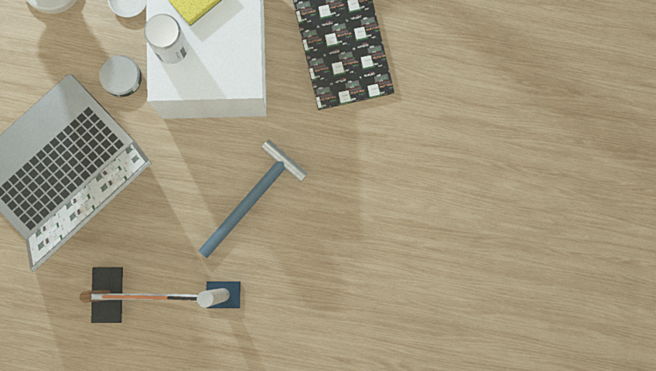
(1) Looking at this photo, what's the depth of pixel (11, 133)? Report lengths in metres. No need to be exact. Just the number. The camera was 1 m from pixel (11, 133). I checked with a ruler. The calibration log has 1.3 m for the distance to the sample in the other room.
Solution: 1
